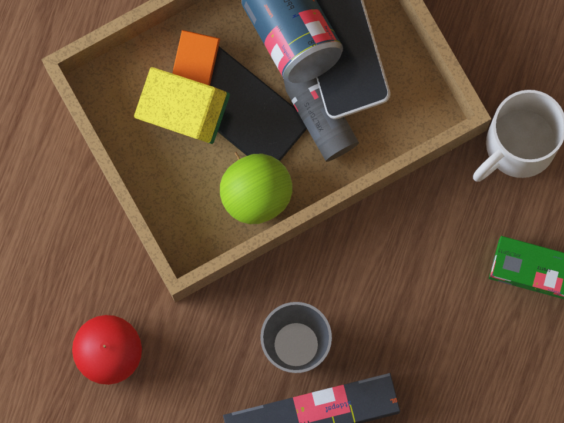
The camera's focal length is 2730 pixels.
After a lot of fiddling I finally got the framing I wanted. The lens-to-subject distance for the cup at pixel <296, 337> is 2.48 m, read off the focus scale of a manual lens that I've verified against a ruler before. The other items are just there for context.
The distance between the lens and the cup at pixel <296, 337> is 2.48 m.
